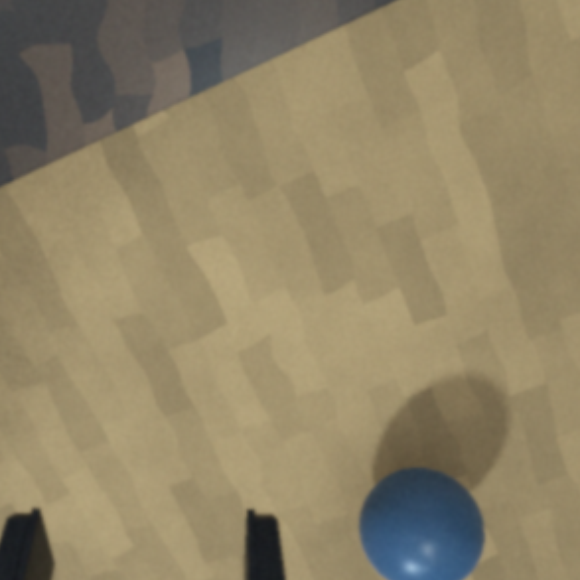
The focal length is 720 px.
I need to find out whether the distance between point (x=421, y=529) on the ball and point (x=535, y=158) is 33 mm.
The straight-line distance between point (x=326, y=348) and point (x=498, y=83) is 92 mm.
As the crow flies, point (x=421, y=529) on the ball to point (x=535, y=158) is 115 mm.
